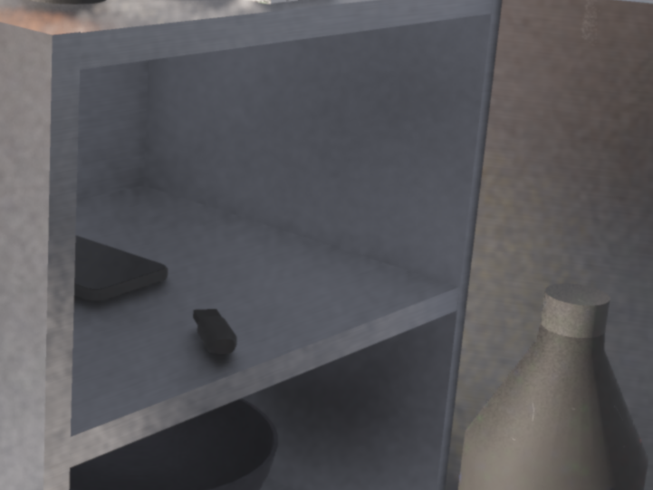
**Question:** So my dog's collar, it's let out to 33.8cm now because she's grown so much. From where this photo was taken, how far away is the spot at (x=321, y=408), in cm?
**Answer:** Roughly 106.6cm.

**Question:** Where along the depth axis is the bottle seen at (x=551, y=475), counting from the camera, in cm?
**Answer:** Roughly 66.1cm.

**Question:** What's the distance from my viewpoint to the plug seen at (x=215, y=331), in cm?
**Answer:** Roughly 82cm.

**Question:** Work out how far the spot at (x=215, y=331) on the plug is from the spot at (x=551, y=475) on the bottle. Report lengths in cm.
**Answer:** Roughly 23.6cm.

